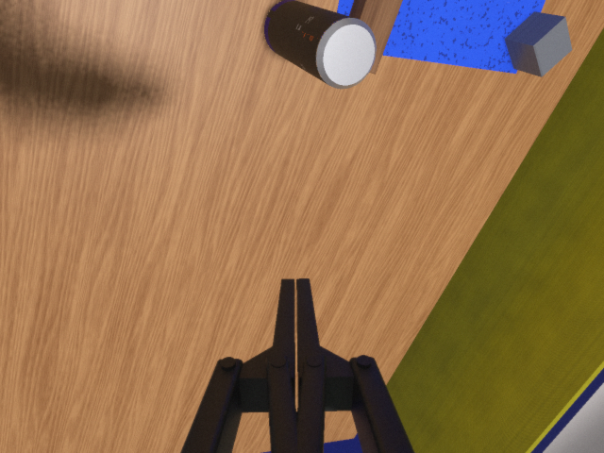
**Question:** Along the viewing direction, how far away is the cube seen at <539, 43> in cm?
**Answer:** ~51.7 cm

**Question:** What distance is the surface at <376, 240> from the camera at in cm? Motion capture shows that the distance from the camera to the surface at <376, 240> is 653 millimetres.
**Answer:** 65.3 cm

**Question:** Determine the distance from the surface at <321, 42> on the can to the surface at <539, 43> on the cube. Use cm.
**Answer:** ~33.6 cm

